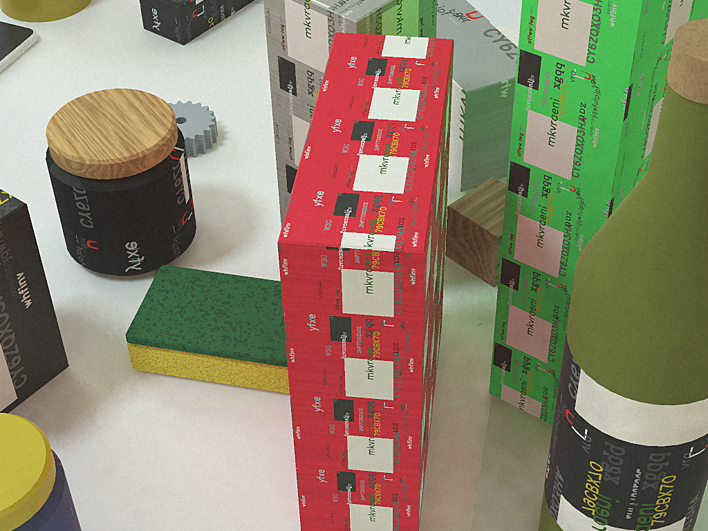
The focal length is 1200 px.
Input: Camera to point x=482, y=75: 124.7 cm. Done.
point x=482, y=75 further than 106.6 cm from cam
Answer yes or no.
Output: Yes.
